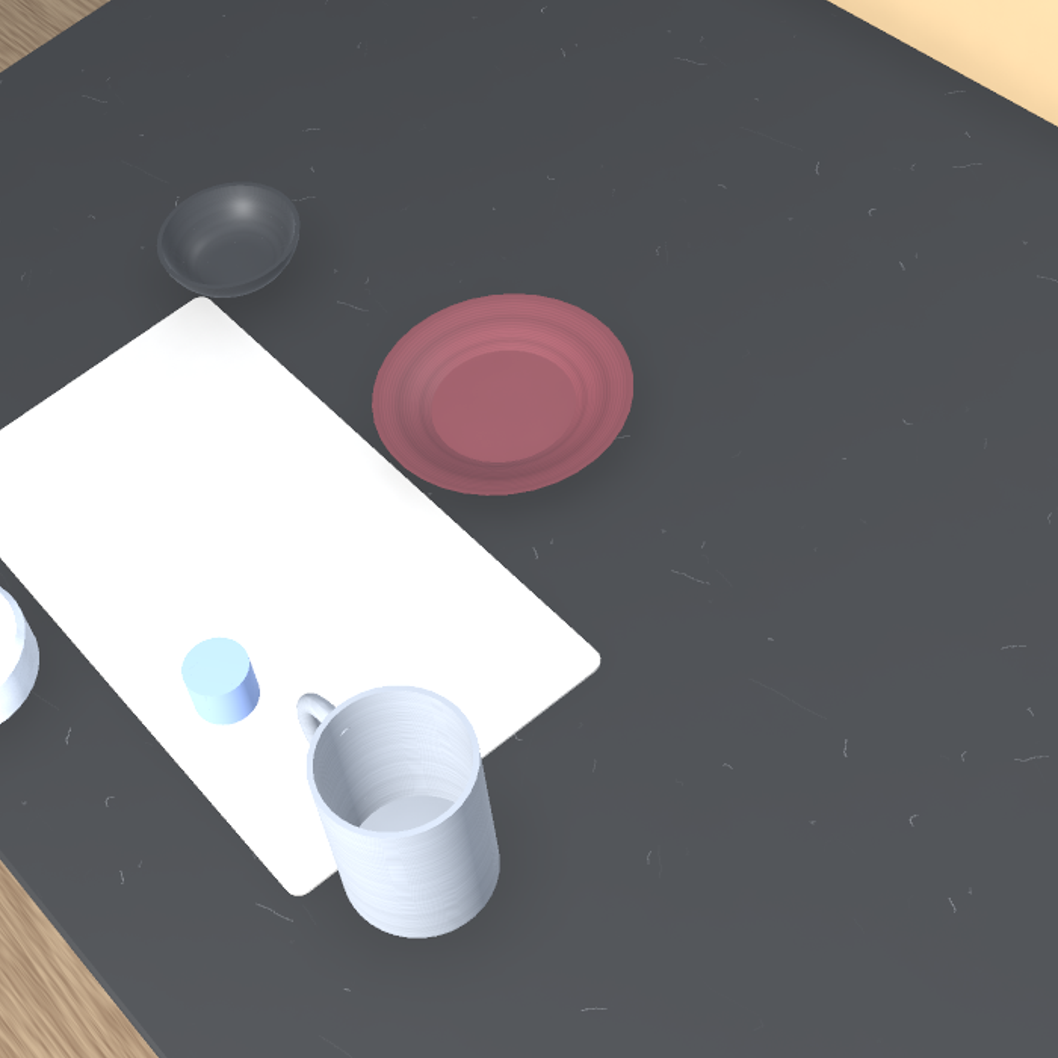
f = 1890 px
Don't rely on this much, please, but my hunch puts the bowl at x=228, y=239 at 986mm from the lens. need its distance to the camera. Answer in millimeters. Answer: 1189mm.
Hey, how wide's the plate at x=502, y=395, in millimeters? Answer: 145mm.
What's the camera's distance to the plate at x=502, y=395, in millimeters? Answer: 1078mm.
